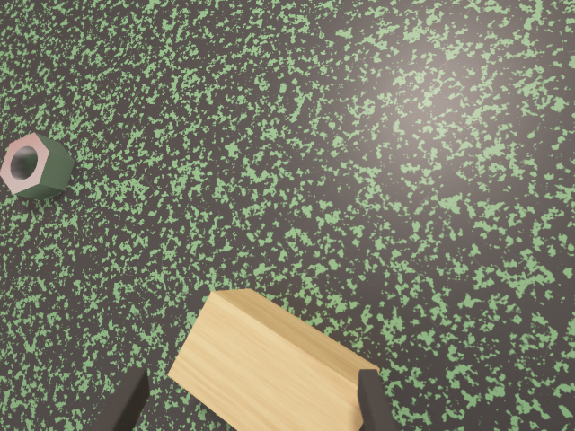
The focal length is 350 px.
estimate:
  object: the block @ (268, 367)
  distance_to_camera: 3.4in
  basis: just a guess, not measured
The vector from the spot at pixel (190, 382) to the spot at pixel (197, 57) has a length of 7.9in.
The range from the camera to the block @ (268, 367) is 5.7in.
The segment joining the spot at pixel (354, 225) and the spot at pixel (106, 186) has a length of 6.7in.
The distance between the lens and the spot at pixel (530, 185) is 6.7in.
